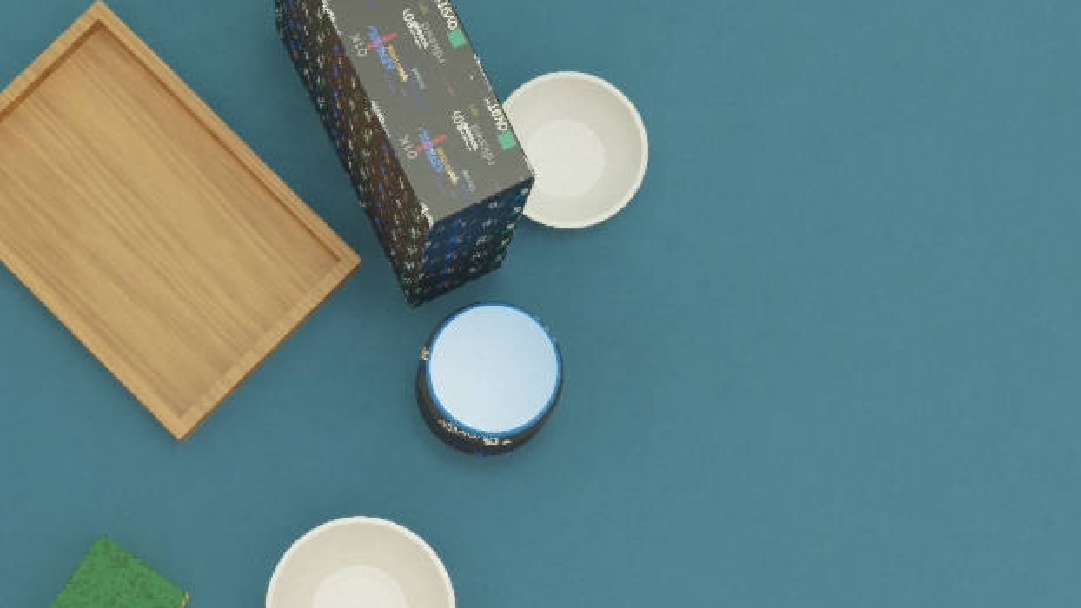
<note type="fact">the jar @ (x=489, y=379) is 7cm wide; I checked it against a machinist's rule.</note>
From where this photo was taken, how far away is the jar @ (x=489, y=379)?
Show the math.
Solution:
Real size = 7.0 cm (given)
Edge pixels: (429, 339), (546, 417)
Size in the image = √((546 - 429)² + (417 - 339)²) = 141 px
Focal length ≈ 3160 px
Distance = focal length · real size / size in the image = 3160 · 7.0 / 141 = 156.9 cm
